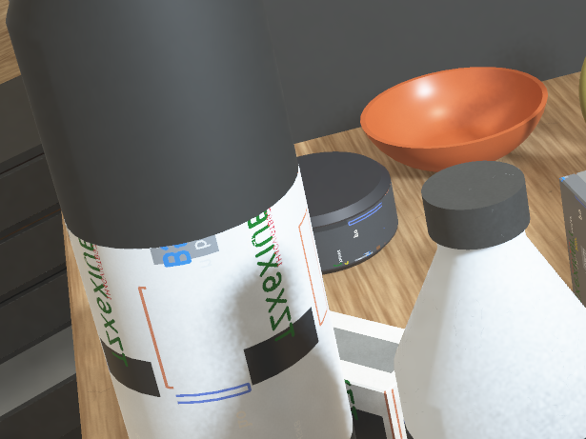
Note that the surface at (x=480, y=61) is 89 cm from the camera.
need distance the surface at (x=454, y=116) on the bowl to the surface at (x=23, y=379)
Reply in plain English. A string stretched from the surface at (x=454, y=116) on the bowl to the surface at (x=23, y=379) would measure 117.3 cm.
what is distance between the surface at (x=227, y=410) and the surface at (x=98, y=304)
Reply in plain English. The 3D distance between the surface at (x=227, y=410) and the surface at (x=98, y=304) comes to 4.7 cm.
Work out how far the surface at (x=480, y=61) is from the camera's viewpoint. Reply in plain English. The z-distance from the camera to the surface at (x=480, y=61) is 89 cm.
